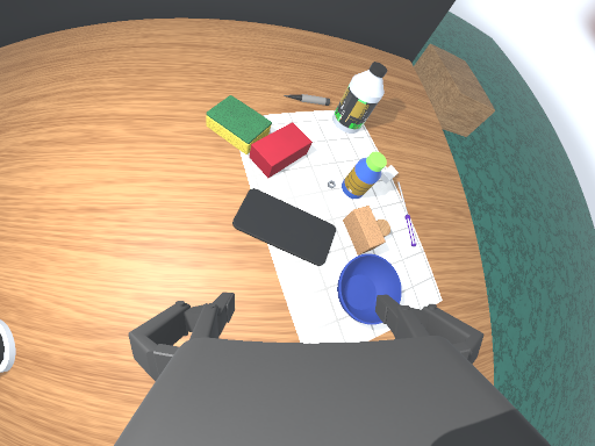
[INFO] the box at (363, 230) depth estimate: 41.2 cm.
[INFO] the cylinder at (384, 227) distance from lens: 45.1 cm.
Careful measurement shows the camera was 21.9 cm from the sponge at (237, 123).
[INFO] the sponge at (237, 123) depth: 21.9 cm.
